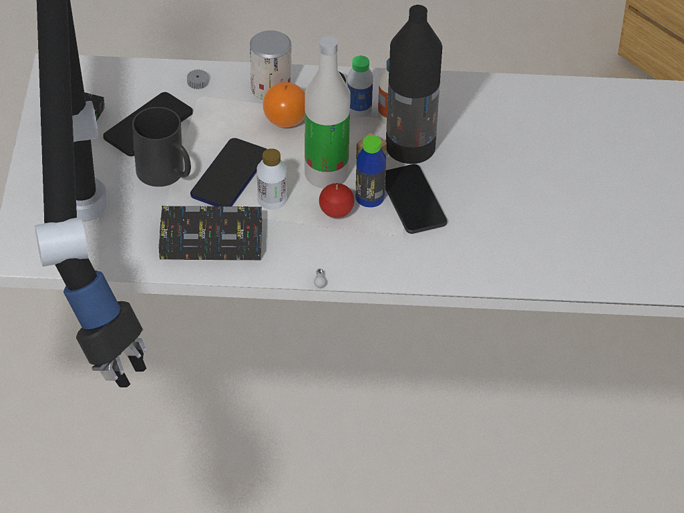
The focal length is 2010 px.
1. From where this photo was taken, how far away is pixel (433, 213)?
343 cm
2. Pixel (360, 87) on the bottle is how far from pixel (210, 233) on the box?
41 cm
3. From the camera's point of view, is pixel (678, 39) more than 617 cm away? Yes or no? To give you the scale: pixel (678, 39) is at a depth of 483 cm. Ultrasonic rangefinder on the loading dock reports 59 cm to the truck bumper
no
